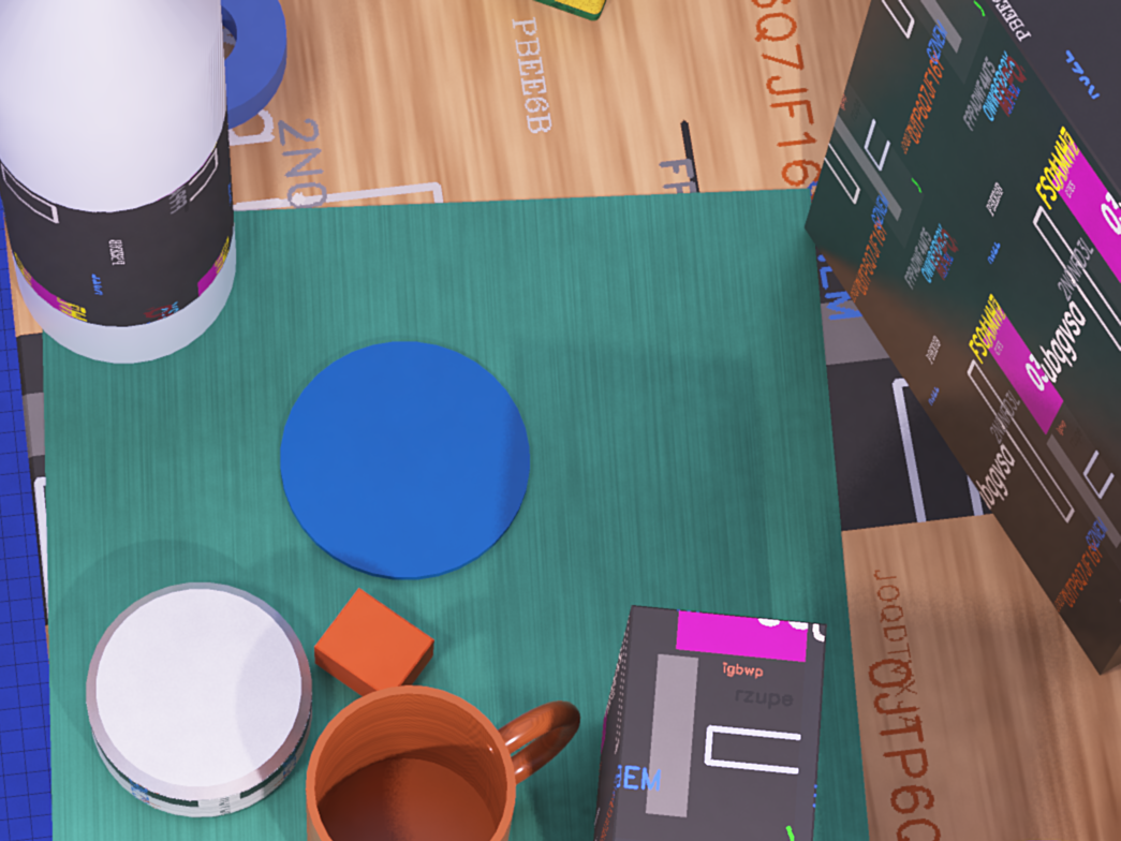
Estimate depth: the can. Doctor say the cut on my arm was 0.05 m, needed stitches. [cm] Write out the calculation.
True size ≈ 8.4 cm
Edges: (86, 699), (311, 699)
Apparent size = 311 − 86 = 225 px
Focal length ≈ 3930 px
Depth = focal length × true size / apparent size = 3930 × 8.4 / 225 = 146.7 cm
